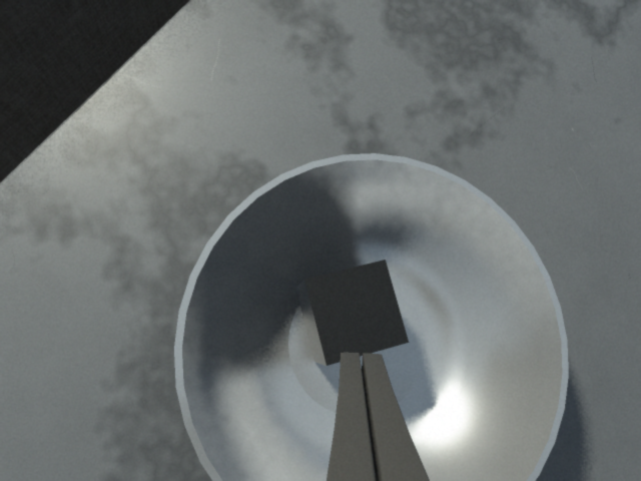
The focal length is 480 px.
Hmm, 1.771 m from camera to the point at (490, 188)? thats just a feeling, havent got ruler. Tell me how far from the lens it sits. ~0.278 m.
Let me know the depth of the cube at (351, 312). ~0.209 m.
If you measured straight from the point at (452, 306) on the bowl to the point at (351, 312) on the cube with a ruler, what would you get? ~0.069 m.
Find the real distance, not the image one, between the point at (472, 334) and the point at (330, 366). ~0.074 m.
